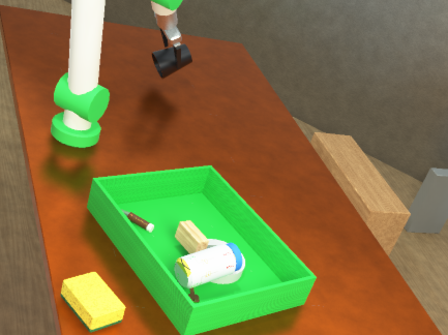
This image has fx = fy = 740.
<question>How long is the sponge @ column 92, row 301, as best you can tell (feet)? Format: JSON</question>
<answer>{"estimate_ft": 0.4}</answer>
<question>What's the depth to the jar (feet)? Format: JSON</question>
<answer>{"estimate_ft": 4.6}</answer>
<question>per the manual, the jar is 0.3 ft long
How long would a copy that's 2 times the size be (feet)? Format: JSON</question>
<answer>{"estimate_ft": 0.6}</answer>
